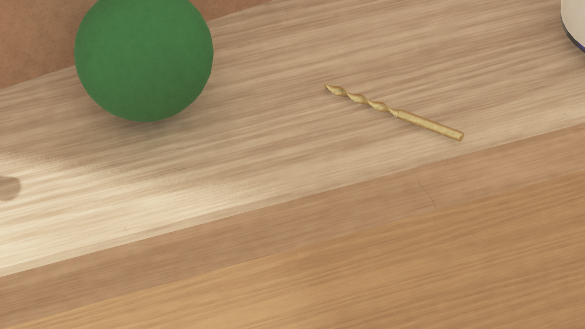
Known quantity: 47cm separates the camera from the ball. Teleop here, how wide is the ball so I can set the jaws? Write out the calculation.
Depth = 47.0 cm (as stated)
Opposite edges: (94, 3), (192, 101)
Apparent size = √((192 − 94)² + (101 − 3)²) = 139 px
Focal length ≈ 1310 px
Actual size = depth × apparent size ÷ focal length = 47.0 × 139 ÷ 1310 = 5.0 cm
